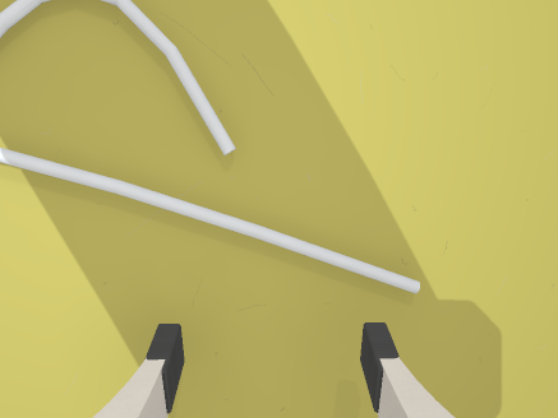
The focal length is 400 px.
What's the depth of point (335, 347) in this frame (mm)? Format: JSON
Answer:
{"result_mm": 166}
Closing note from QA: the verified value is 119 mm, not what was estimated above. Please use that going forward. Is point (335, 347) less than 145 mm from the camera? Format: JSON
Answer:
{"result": true}
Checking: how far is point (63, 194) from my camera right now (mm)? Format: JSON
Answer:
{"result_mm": 104}
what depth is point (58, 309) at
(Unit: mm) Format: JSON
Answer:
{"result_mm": 106}
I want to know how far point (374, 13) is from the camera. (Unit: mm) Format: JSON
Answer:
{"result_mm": 114}
